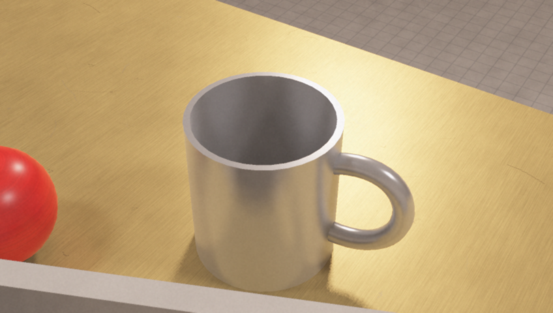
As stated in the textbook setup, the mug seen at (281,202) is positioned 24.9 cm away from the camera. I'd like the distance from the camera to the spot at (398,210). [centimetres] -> 25.7
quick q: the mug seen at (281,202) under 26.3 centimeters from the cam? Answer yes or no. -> yes
